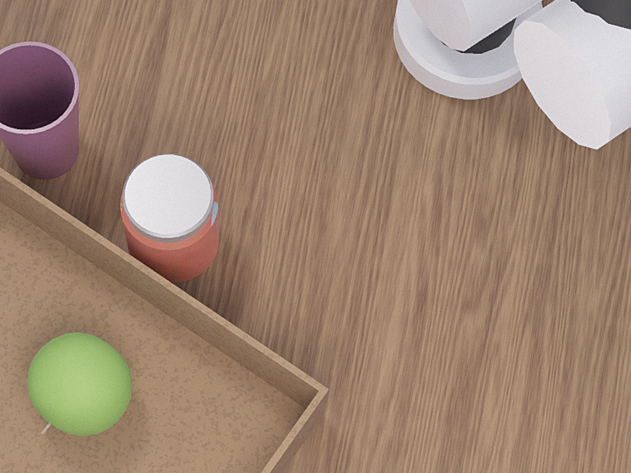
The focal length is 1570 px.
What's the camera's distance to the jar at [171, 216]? 113.4 cm.
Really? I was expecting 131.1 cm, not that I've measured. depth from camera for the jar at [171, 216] 113.4 cm.
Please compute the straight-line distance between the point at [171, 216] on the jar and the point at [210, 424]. 16.5 cm.
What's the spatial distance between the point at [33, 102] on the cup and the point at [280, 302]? 25 cm.
